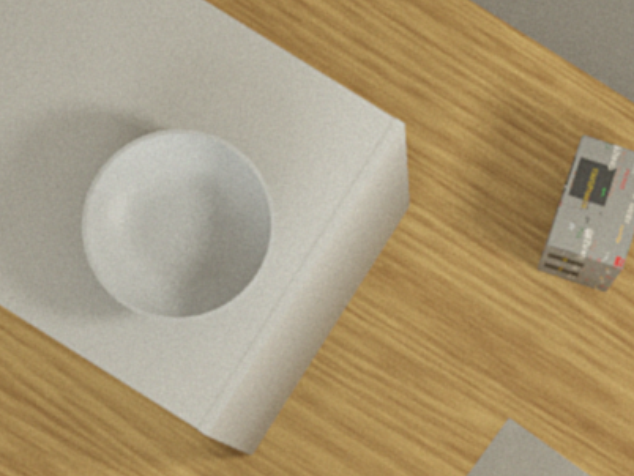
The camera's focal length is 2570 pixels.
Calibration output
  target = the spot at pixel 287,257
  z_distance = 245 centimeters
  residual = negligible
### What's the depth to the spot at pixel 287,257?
245 centimeters

